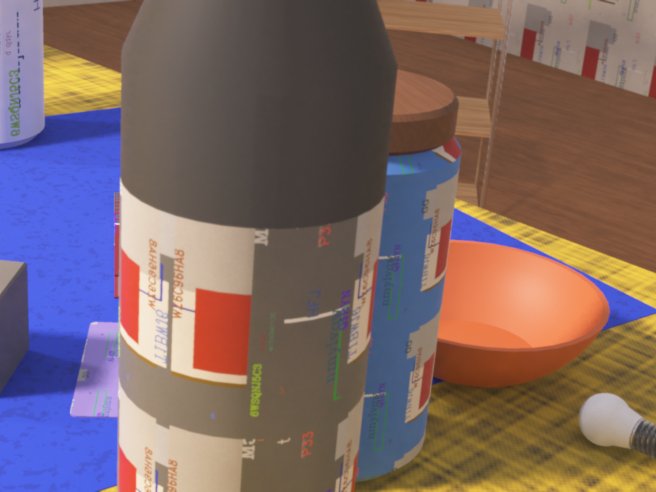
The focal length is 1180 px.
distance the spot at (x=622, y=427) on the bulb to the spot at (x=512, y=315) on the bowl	11.4 cm
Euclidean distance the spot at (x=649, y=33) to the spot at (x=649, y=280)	312.8 cm
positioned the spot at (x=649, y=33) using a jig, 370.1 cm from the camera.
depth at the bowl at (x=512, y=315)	60.6 cm
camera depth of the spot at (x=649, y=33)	370.1 cm
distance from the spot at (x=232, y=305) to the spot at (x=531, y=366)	23.5 cm
